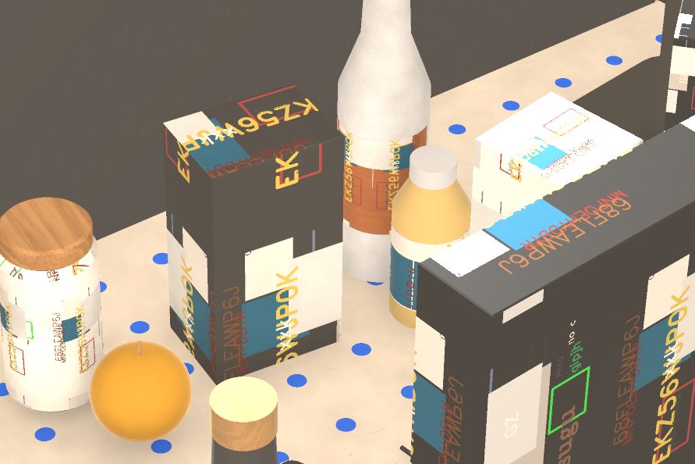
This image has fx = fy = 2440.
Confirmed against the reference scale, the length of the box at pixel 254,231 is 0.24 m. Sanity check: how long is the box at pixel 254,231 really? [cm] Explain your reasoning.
Actual size = 24.0 cm (as stated)
No estimate is needed, so the answer is 24.0 cm.
